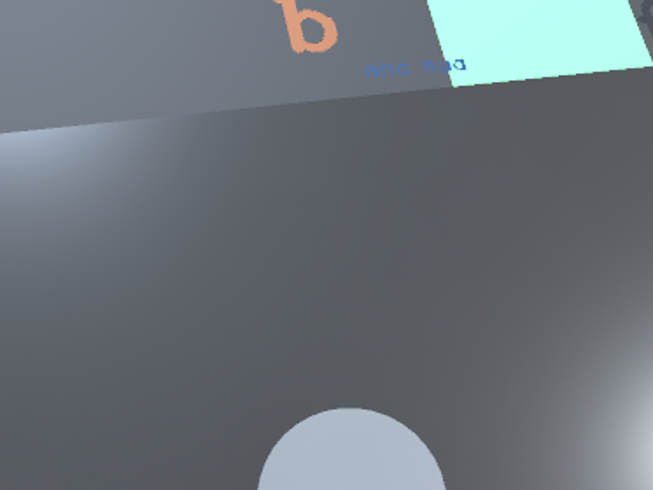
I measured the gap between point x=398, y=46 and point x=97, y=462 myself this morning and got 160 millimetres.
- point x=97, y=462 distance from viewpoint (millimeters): 240
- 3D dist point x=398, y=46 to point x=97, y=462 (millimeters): 160
